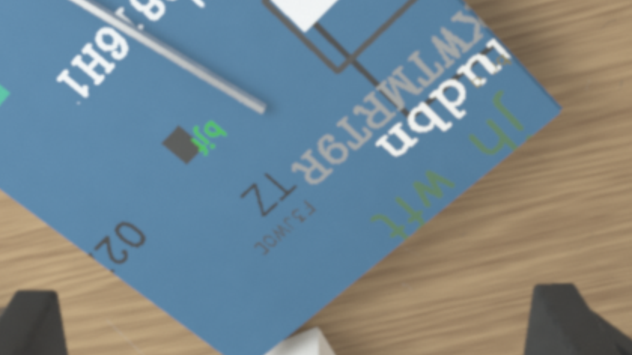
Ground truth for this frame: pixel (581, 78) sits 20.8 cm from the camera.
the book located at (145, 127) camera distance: 19.3 cm
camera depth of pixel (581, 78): 20.8 cm
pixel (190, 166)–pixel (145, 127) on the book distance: 1.7 cm
